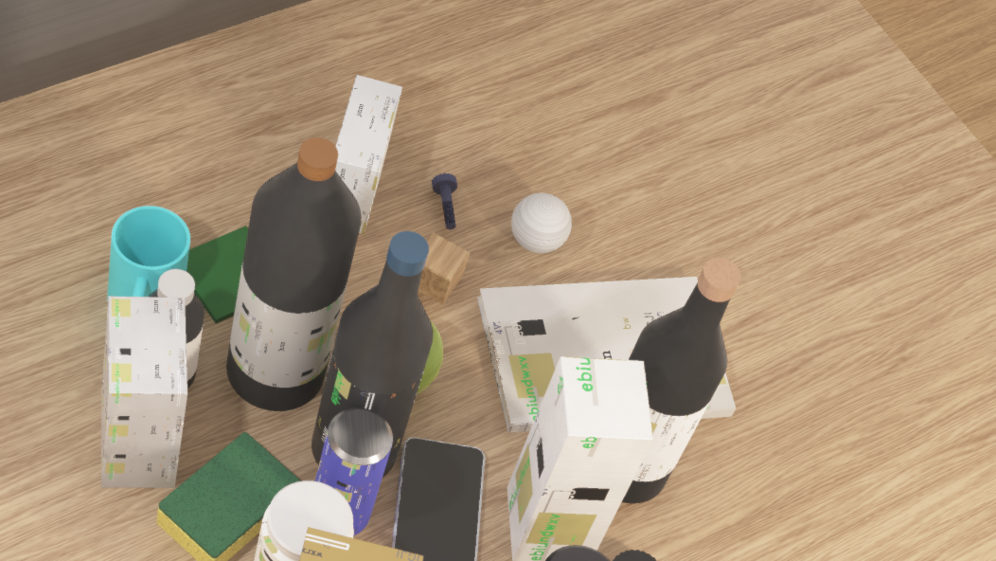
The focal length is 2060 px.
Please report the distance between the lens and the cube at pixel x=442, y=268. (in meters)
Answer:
1.87
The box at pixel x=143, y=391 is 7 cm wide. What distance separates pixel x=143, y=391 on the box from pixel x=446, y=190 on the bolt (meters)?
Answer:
0.47
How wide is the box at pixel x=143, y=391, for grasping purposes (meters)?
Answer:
0.07
